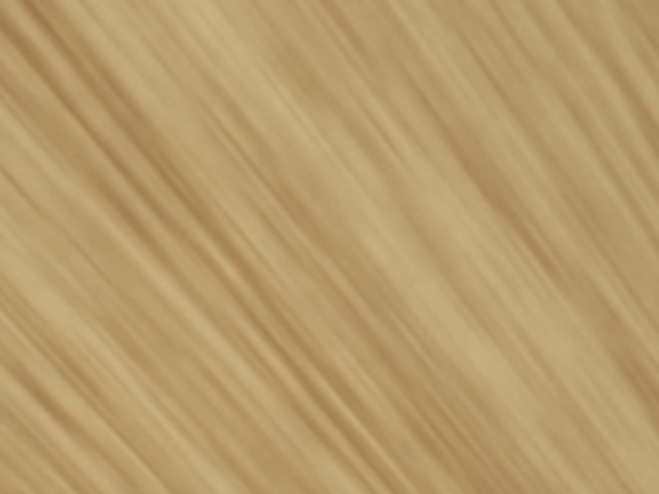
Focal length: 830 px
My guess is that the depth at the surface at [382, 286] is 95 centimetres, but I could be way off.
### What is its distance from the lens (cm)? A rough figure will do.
18 centimetres.

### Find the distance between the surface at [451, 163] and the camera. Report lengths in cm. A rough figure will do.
17 centimetres.

